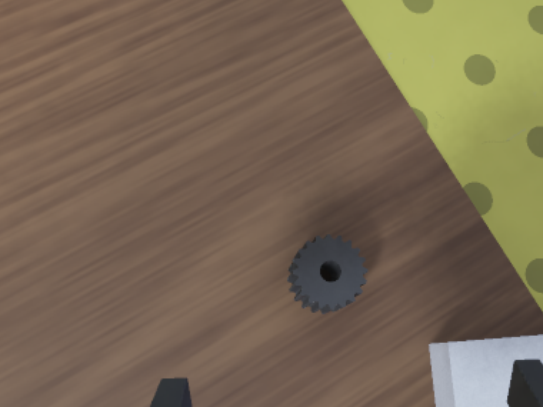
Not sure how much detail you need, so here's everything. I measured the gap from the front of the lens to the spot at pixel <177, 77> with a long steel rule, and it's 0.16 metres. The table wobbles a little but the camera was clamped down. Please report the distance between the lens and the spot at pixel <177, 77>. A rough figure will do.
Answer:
0.16 metres.
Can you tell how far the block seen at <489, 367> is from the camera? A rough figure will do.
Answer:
0.13 metres.
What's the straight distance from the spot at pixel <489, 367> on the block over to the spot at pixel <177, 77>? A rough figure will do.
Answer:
0.11 metres.
